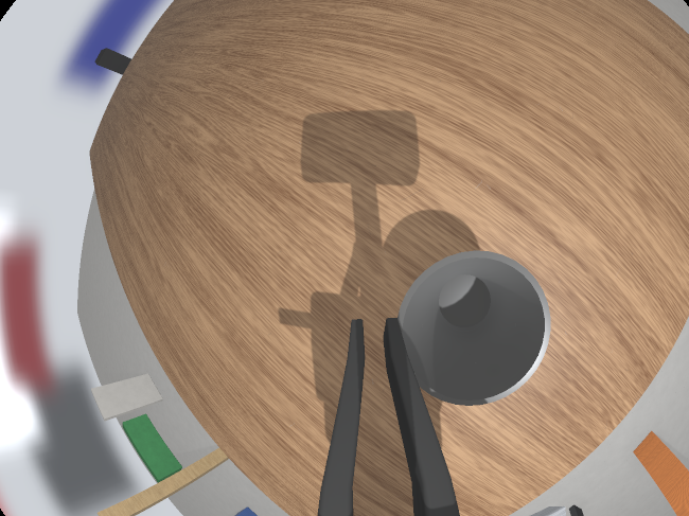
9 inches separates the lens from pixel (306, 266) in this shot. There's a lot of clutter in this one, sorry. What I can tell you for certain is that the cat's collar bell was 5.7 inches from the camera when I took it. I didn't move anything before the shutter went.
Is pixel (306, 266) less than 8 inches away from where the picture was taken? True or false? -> false
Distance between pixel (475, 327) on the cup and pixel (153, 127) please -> about 24 inches
